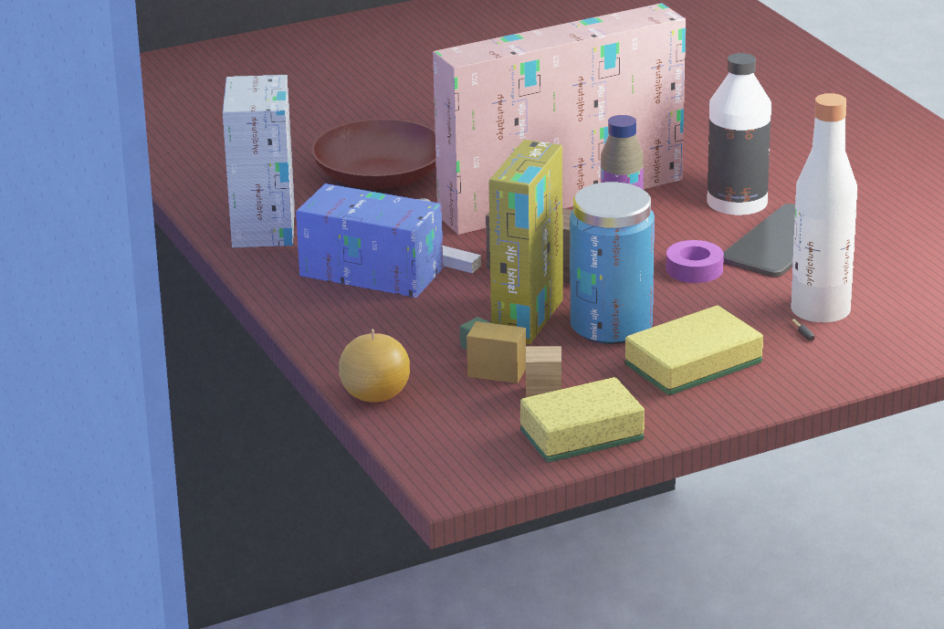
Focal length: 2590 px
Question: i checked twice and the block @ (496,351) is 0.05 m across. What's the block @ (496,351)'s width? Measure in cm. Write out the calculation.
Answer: Real size ≈ 5.0 cm (your figure)
So the width is 5.0 cm.
